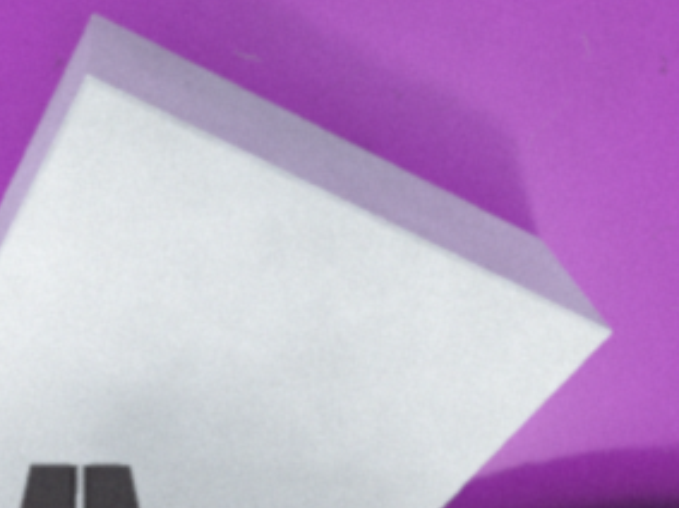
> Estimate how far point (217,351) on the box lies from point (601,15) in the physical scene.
Straight line: 0.09 m.
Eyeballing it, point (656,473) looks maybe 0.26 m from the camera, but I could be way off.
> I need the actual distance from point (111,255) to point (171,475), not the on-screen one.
Roughly 0.05 m in a straight line.
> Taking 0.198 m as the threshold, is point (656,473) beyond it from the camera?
Yep.
